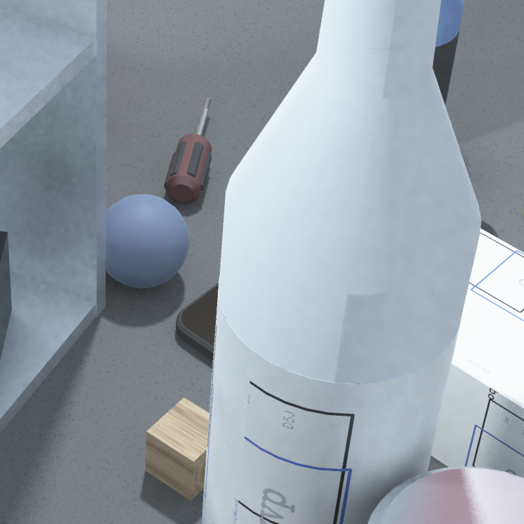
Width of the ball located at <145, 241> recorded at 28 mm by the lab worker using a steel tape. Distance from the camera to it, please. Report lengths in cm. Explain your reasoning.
Actual size = 2.8 cm (as stated)
Opposite edges: (106, 241), (189, 241)
Size in pixels = 189 - 106 = 83 px
Focal length ~ 1450 px
Depth = focal length * actual size / size in pixels = 1450 * 2.8 / 83 = 48.9 cm
